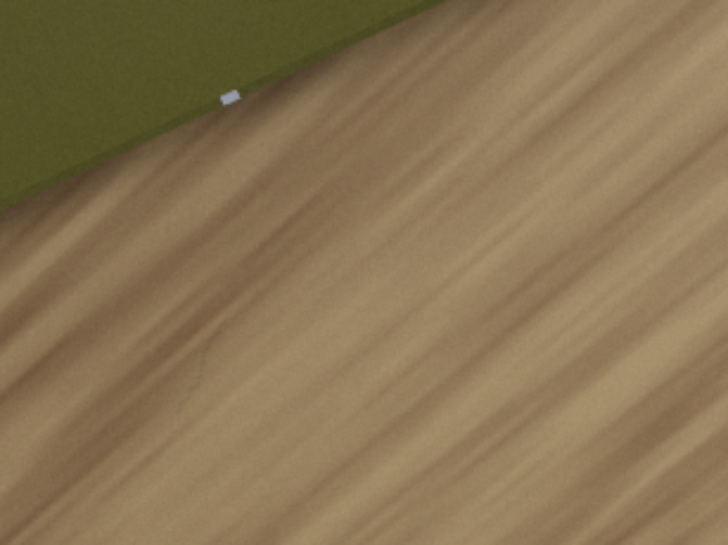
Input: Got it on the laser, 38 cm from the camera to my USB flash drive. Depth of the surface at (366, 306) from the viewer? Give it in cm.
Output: about 15 cm
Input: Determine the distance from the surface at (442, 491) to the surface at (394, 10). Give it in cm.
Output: about 6 cm
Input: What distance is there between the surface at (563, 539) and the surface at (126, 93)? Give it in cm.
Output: about 7 cm
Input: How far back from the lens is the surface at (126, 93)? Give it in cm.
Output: about 14 cm
